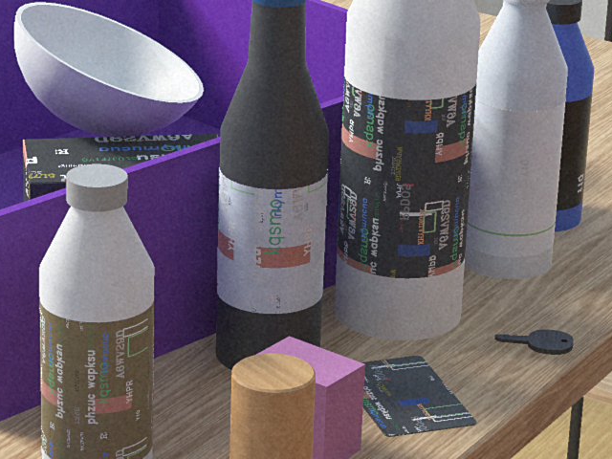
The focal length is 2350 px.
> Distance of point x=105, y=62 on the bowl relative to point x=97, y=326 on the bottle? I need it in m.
Around 0.38 metres.
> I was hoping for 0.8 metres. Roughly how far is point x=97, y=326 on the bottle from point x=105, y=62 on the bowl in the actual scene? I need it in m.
They're about 0.38 metres apart.
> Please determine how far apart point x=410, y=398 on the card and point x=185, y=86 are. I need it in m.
Close to 0.29 metres.
